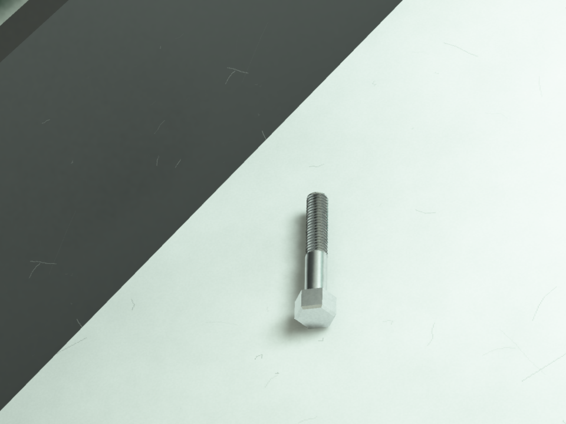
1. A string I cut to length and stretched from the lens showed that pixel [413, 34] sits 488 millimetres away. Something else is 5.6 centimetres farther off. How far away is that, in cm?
54.4 centimetres
